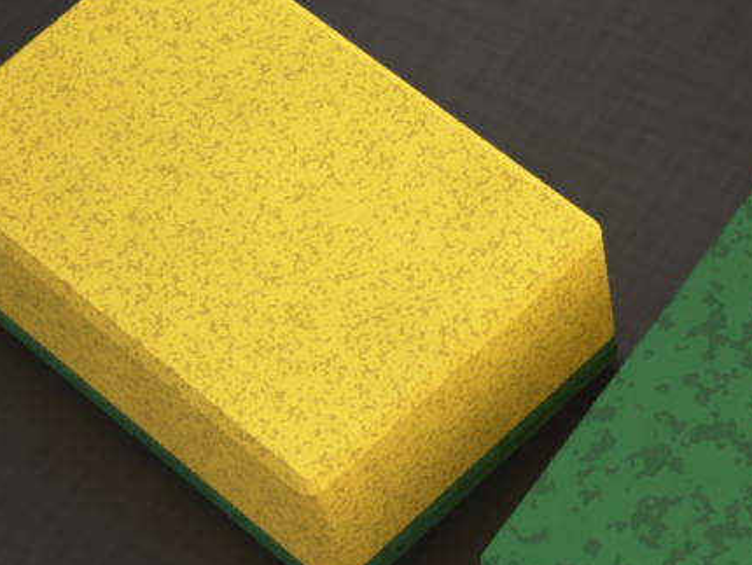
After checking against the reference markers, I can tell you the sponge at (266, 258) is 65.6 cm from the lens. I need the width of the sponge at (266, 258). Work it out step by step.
Distance: about 65.6 cm, as given
Endpoints: (117, 420), (402, 81)
Size in pixels = sqrt((402 - 117)^2 + (420 - 81)^2) = 443 px
Focal length: about 3510 px
Real size = distance * size in pixels / focal length = 65.6 * 443 / 3510 = 8.3 cm
